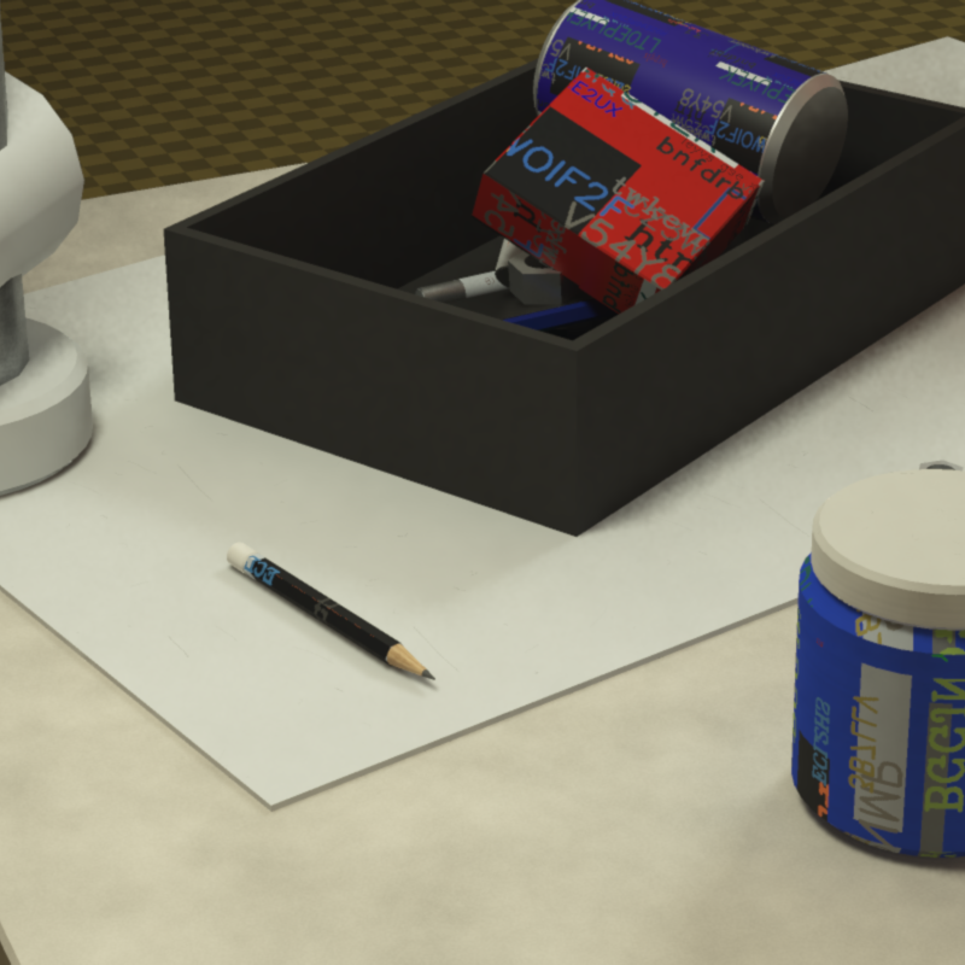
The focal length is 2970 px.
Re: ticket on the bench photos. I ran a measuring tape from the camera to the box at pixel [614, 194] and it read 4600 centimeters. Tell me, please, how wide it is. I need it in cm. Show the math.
4600 centimeters can't be right, so I'll go by the picture.
Depth ≈ 116.0 cm
Endpoints: (521, 135), (710, 260)
Size in pixels = √((710 − 521)² + (260 − 135)²) = 227 px
Physical size = depth × size in pixels ÷ focal length = 116.0 × 227 ÷ 2970 = 8.9 cm
